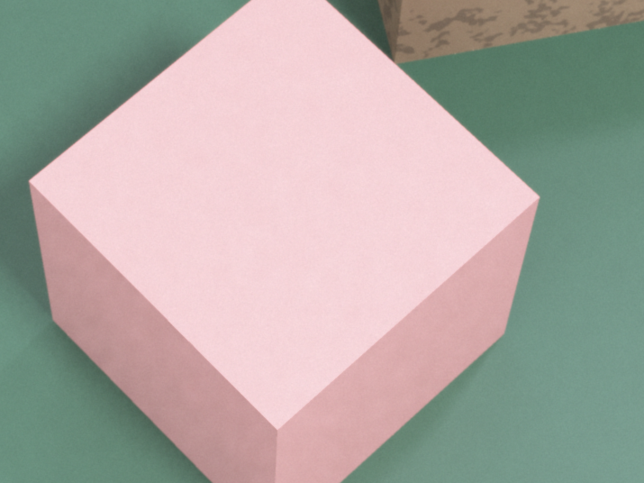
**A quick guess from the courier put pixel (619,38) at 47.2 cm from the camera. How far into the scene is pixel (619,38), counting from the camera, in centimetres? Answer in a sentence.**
Measured from the camera, pixel (619,38) is 41.3 cm away.

